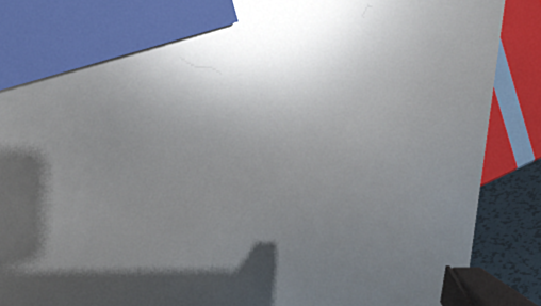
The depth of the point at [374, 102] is 23 cm.
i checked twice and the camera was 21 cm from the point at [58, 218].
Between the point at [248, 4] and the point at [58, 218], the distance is 11 cm.
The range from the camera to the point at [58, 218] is 21 cm.
